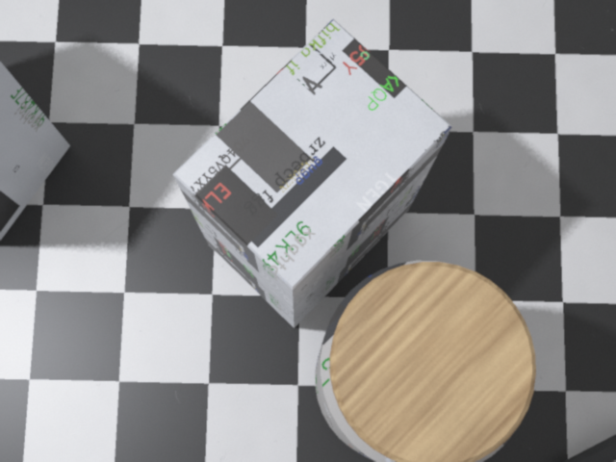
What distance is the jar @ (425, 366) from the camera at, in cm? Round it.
Along the camera's viewing axis, the jar @ (425, 366) is 37 centimetres out.
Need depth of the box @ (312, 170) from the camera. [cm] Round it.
The camera depth at the box @ (312, 170) is 38 centimetres.
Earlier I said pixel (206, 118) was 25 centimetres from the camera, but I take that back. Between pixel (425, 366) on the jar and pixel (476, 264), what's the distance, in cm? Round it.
Between pixel (425, 366) on the jar and pixel (476, 264), the distance is 17 centimetres.
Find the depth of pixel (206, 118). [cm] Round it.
Along the camera's viewing axis, pixel (206, 118) is 55 centimetres out.
